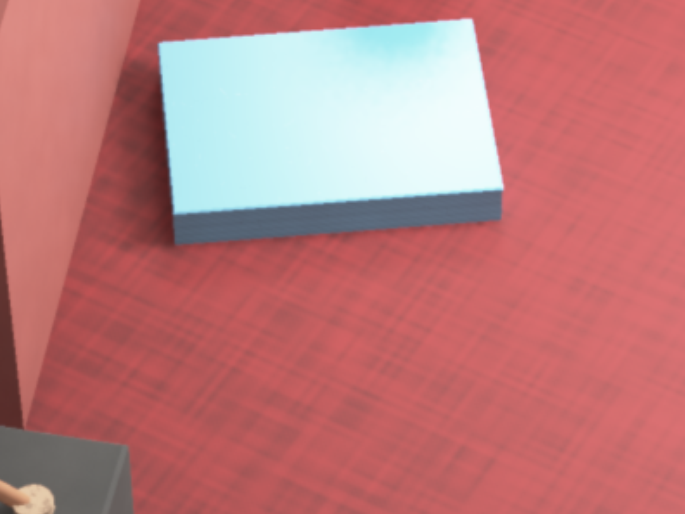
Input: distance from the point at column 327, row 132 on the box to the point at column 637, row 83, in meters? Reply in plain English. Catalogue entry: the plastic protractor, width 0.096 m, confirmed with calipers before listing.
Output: The Euclidean distance from the point at column 327, row 132 on the box to the point at column 637, row 83 measures 0.16 m.
